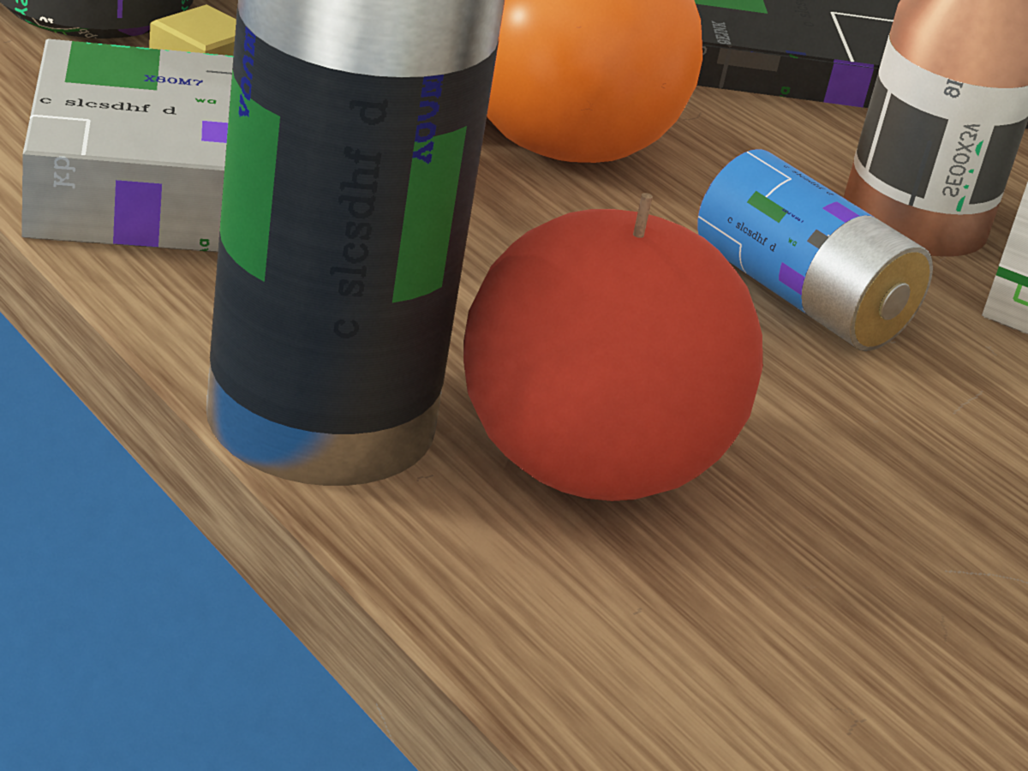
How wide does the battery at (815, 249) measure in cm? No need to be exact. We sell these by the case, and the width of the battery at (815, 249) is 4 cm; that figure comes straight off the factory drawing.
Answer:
4 cm
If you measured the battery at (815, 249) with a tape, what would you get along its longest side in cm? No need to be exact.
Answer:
8 cm
